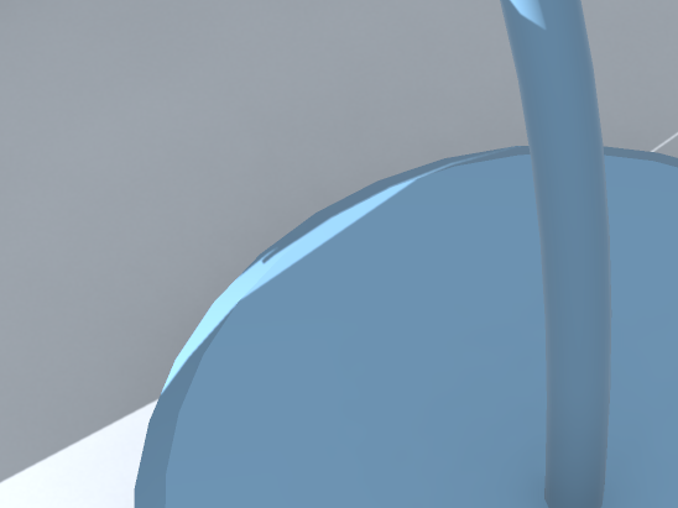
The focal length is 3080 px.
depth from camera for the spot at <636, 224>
About 471 mm from the camera.
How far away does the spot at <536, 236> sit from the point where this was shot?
Maybe 470 mm.
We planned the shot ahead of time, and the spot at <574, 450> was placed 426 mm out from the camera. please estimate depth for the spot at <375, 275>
Depth: 467 mm.
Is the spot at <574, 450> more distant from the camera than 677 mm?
no
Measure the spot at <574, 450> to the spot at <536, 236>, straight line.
Straight line: 53 mm.
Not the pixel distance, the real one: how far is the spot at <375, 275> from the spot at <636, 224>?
41 mm
